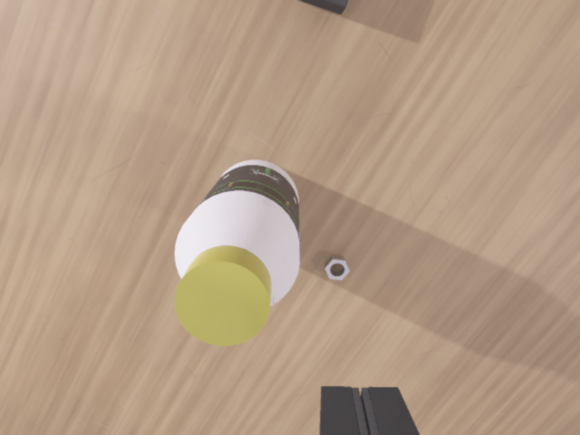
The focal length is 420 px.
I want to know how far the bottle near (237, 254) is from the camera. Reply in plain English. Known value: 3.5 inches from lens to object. The stated value is 3.5 inches.
